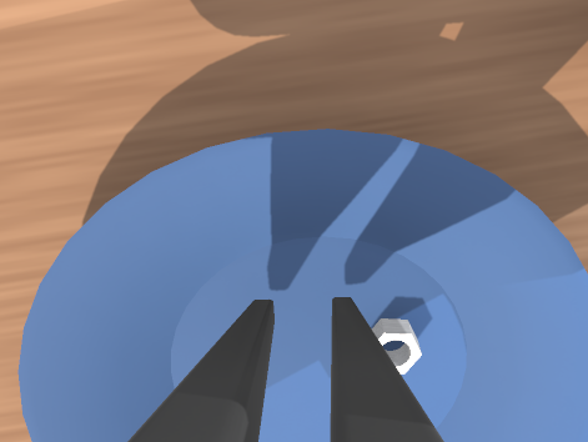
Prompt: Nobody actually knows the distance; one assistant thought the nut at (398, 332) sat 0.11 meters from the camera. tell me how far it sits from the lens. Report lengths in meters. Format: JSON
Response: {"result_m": 0.15}

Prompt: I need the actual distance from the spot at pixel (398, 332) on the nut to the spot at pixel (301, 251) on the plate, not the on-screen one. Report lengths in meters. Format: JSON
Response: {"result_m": 0.03}

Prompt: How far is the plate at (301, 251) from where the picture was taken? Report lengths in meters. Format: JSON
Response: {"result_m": 0.15}

